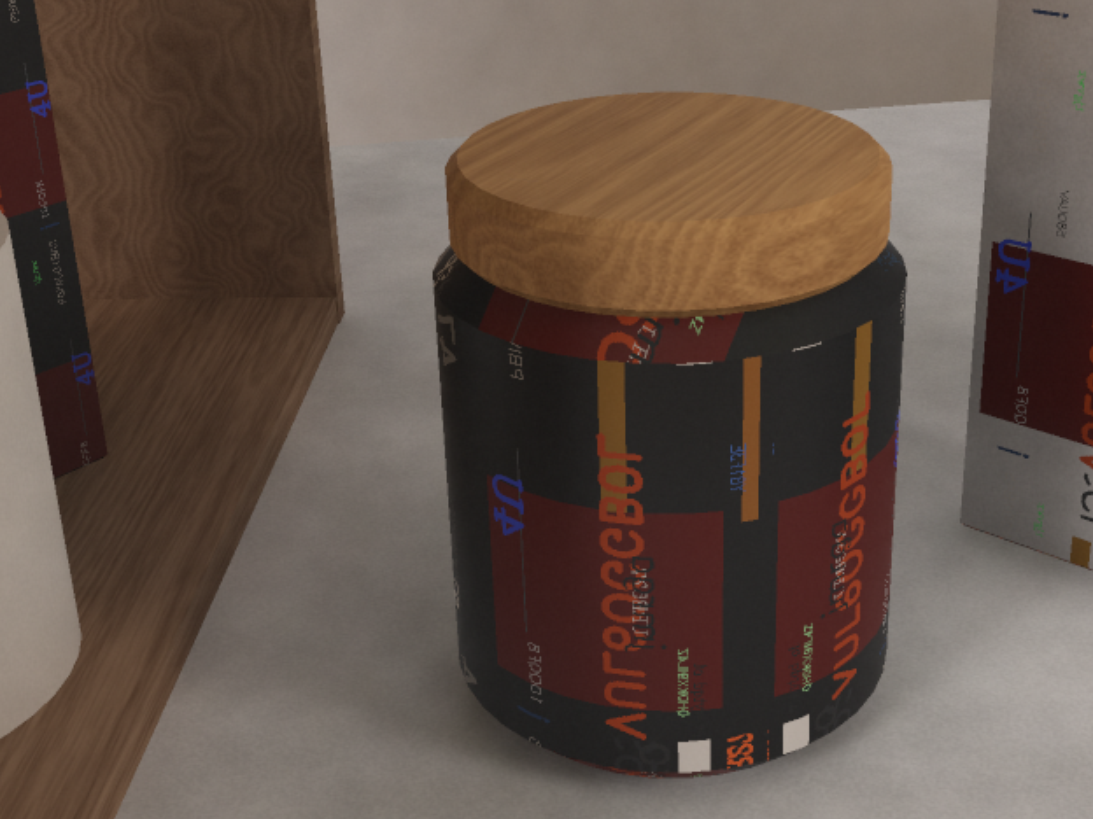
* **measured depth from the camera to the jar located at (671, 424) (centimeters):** 24.3
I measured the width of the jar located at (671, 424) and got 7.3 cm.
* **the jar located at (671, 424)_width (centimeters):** 7.3
